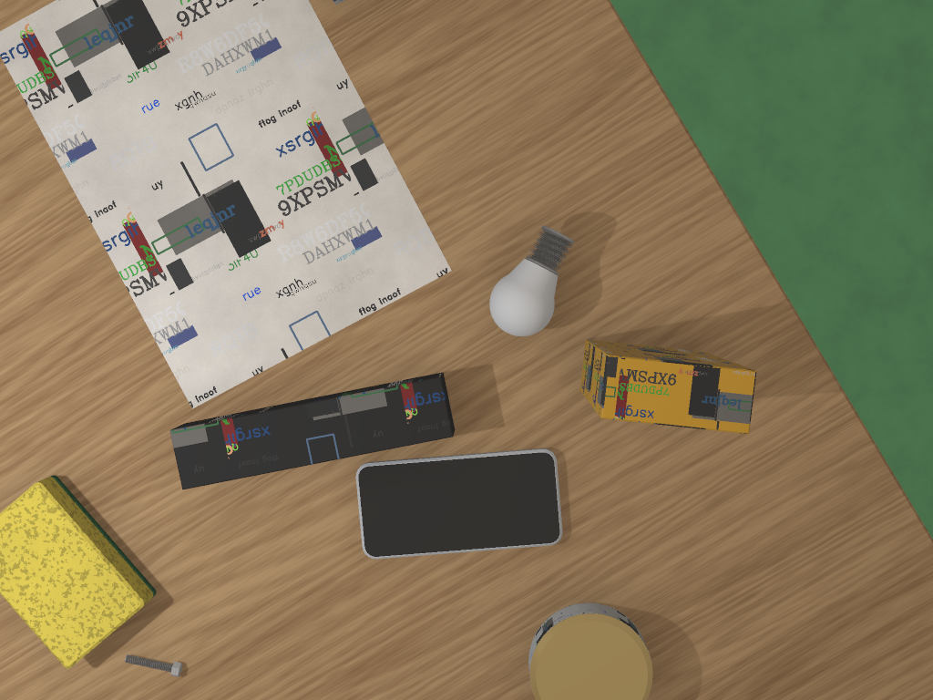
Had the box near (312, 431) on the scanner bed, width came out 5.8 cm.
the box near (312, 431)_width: 5.8 cm
